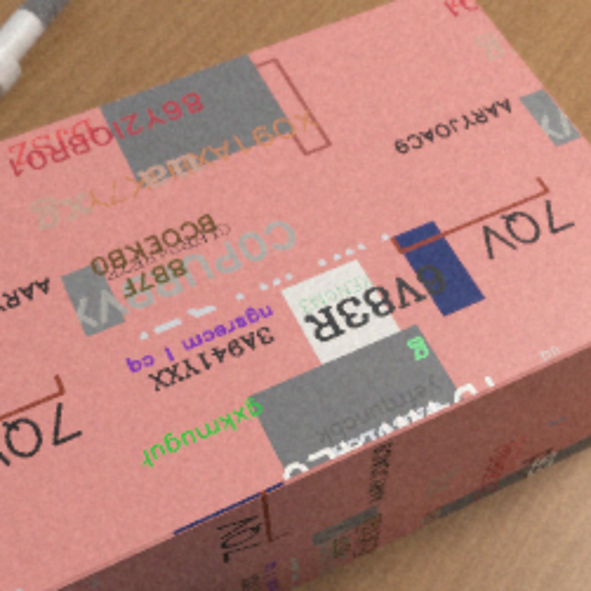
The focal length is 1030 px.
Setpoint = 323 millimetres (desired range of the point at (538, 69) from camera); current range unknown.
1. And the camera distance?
376 millimetres
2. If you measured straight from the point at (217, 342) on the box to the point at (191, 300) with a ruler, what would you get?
13 millimetres
